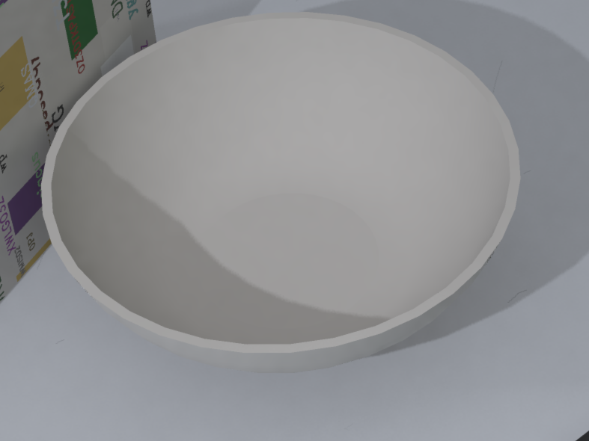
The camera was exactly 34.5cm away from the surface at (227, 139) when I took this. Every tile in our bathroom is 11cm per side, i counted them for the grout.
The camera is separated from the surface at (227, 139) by 34.5cm.
